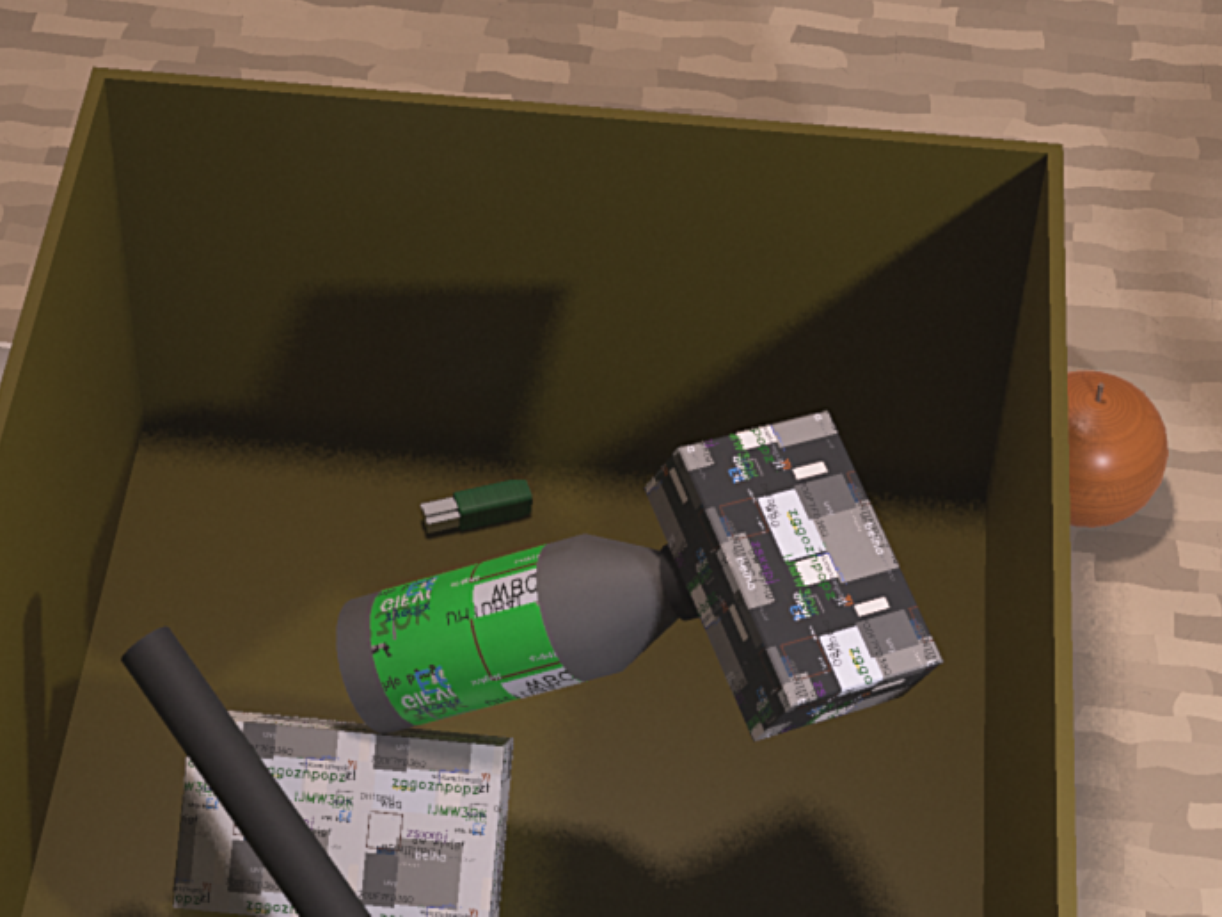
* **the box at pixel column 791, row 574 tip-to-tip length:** 110 mm.
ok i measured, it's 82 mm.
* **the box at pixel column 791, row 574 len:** 82 mm.
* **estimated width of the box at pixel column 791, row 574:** 55 mm.
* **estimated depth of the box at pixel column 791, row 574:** 863 mm.
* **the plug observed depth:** 1063 mm.
